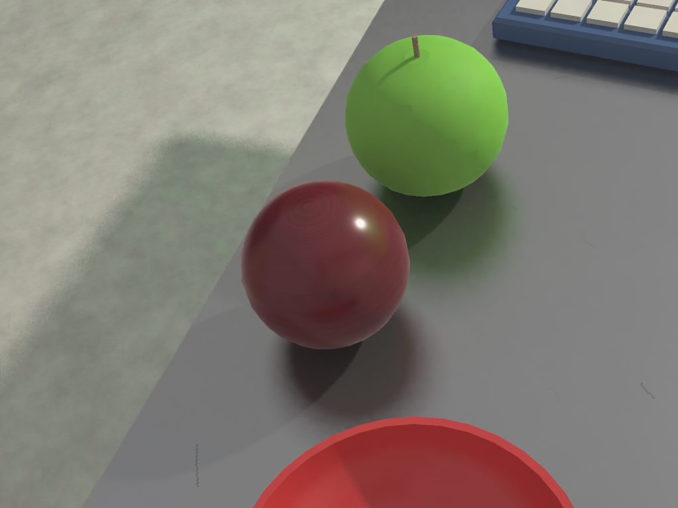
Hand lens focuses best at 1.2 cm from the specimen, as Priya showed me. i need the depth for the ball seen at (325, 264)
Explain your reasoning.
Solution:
Physical span ≈ 6.4 cm
Edge pixels: (241, 264), (409, 264)
Apparent span = 409 - 241 = 168 px
Focal length ≈ 960 px
Depth = focal length · physical span / apparent span = 960 · 6.4 / 168 = 36.6 cm
